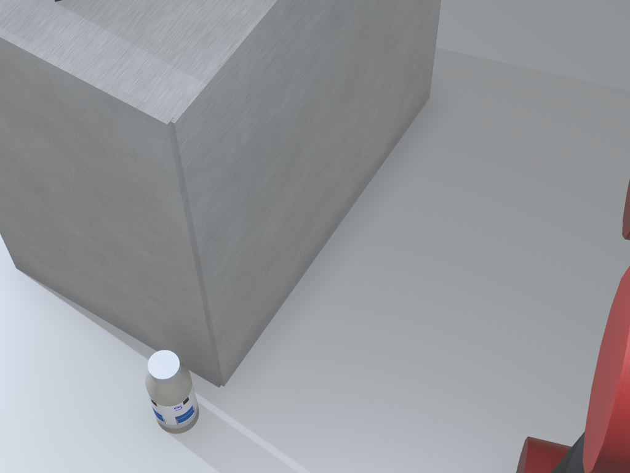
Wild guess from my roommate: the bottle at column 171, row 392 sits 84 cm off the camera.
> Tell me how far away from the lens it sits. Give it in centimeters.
113.7 cm
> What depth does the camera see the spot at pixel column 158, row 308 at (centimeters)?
115.4 cm
